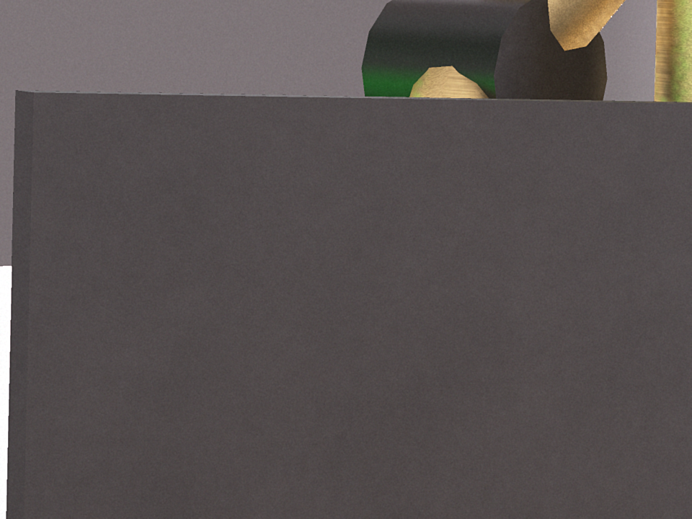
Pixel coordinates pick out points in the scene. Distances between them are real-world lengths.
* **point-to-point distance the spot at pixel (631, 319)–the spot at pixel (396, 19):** 41.5 cm.
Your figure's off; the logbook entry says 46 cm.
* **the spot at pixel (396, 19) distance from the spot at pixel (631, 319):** 46 cm.
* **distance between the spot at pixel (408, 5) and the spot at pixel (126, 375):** 60.9 cm.
